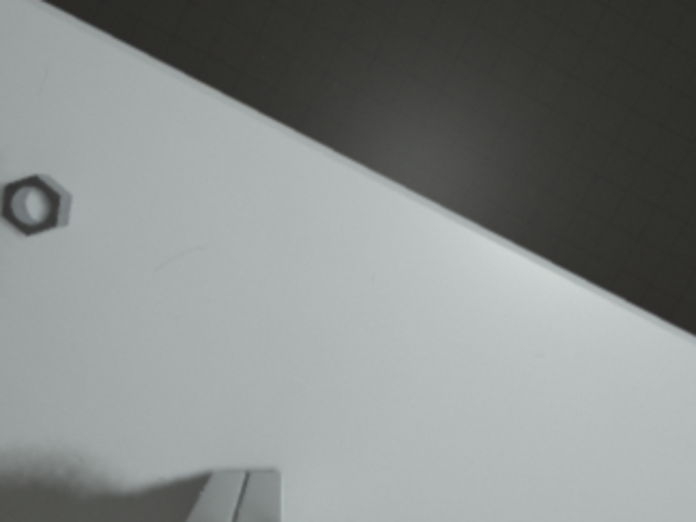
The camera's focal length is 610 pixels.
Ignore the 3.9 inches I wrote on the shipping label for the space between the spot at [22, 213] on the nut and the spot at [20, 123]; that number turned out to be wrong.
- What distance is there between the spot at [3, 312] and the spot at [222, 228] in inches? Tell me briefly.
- 2.3 inches or so.
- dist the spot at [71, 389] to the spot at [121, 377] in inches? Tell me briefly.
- 0.5 inches or so.
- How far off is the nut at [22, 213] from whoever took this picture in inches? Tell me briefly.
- That's 5.7 inches.
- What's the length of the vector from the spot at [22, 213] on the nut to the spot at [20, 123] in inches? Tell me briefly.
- approx 0.8 inches
